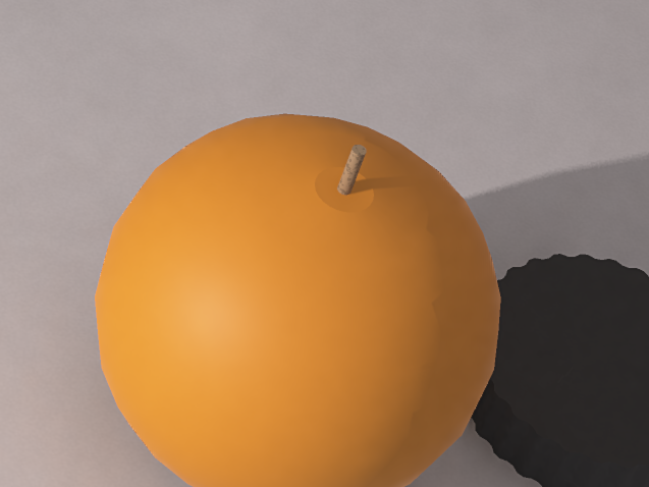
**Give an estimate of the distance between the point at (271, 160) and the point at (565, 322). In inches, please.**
3.7 inches or so.

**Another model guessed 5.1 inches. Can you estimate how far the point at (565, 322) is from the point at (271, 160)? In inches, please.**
roughly 3.7 inches

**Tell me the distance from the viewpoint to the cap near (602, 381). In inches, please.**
The camera is 20.5 inches from the cap near (602, 381).

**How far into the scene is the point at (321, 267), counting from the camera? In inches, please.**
Maybe 17.7 inches.

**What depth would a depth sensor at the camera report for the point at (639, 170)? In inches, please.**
That's 23 inches.

